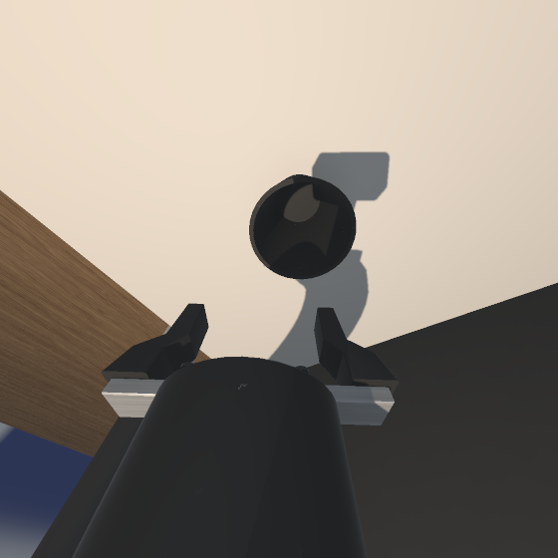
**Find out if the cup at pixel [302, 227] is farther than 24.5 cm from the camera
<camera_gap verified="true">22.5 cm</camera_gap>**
No

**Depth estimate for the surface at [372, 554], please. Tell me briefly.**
35.1 cm from the camera.

